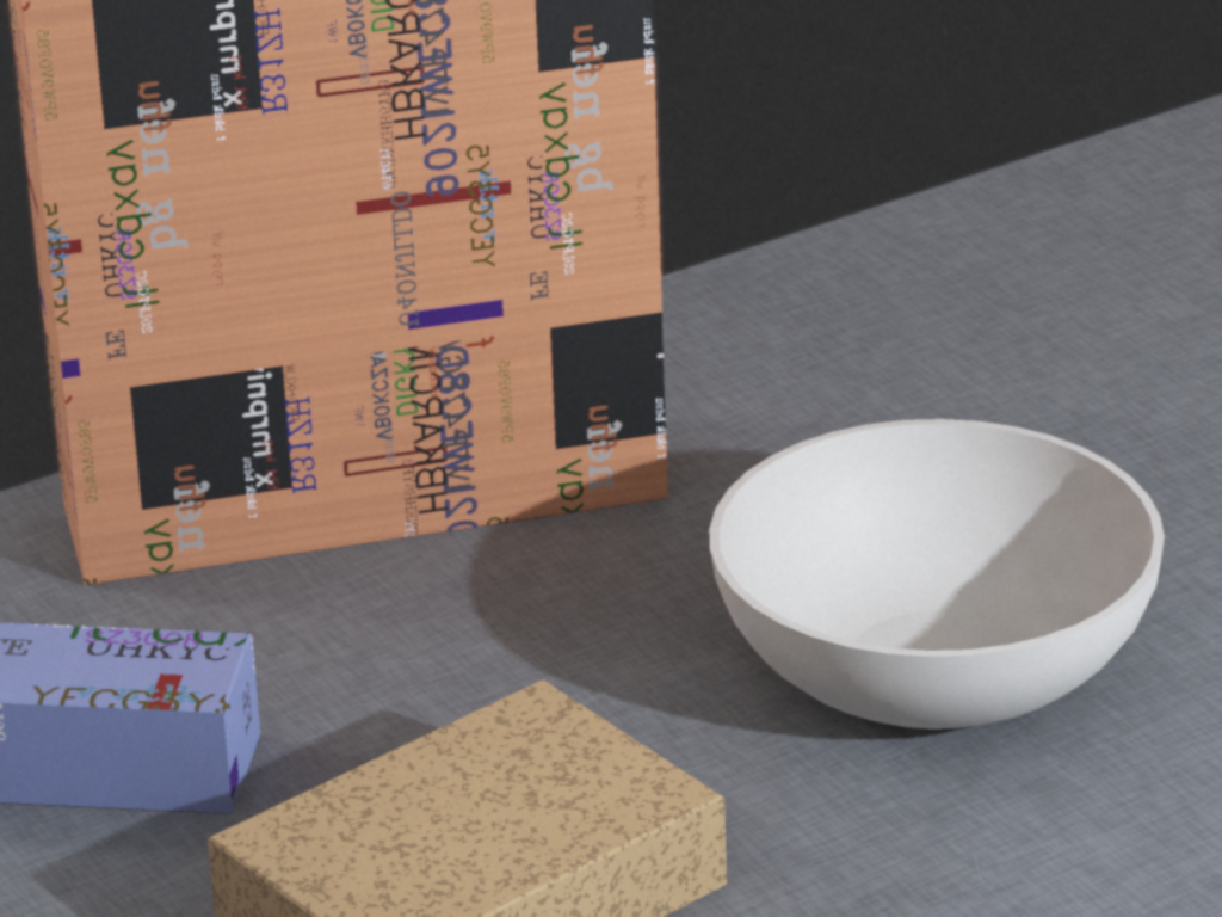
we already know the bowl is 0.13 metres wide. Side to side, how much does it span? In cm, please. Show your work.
Real size ≈ 13.0 cm (your figure)
Answer: 13.0 cm
